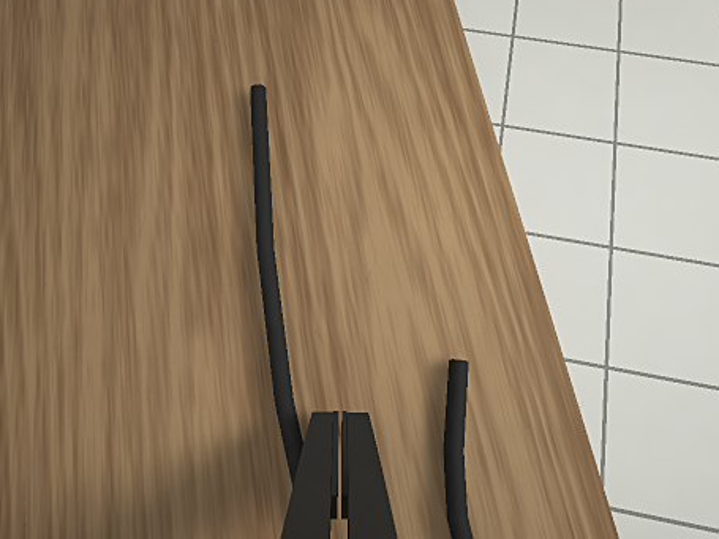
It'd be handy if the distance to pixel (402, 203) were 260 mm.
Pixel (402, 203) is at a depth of 176 mm.
